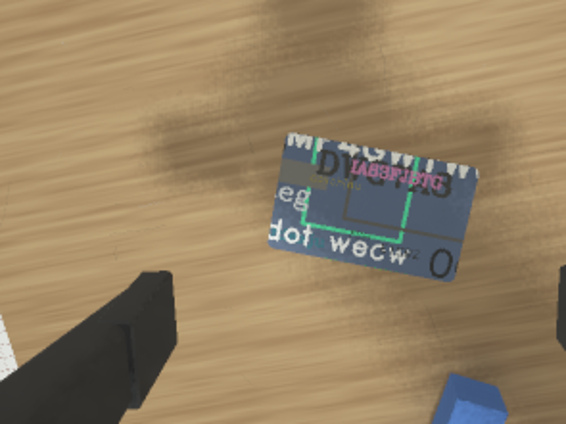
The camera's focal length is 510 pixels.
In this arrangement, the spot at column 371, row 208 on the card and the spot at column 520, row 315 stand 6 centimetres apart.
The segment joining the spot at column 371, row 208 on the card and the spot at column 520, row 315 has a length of 6 centimetres.
